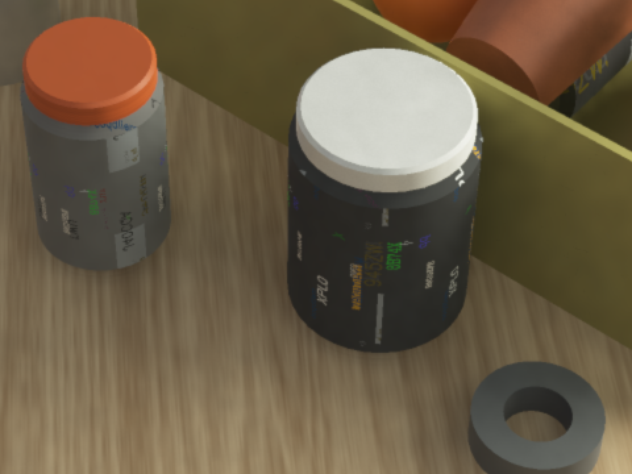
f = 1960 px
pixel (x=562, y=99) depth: 1.021 m.
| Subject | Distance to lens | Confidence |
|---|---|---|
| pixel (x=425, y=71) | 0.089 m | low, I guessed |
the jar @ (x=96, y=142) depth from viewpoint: 0.918 m.
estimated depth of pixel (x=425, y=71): 0.907 m.
